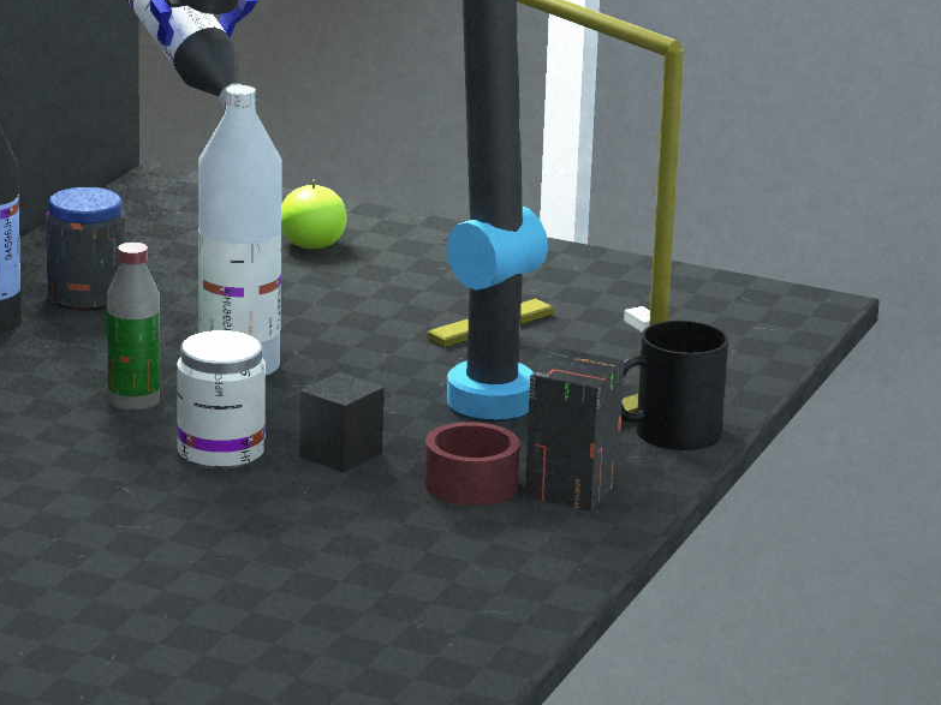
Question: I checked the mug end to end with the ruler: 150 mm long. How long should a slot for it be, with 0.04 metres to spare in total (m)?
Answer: 0.19 metres.

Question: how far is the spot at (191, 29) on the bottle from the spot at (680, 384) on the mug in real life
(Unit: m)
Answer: Roughly 0.76 metres.

